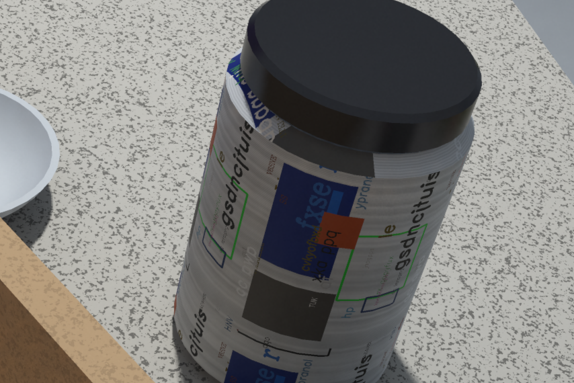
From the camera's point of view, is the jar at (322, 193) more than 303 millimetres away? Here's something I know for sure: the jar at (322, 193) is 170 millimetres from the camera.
No

